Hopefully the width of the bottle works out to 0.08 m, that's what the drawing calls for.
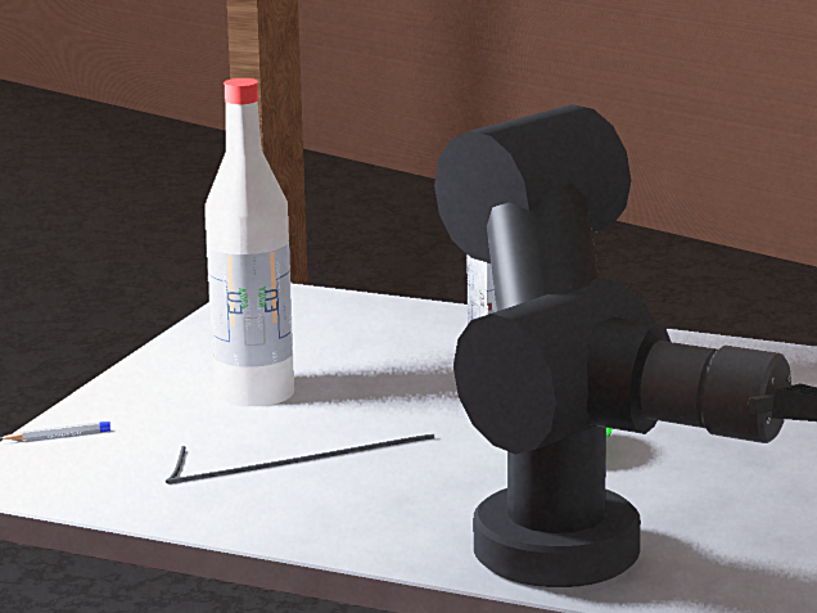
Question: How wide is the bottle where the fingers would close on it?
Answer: 0.07 m

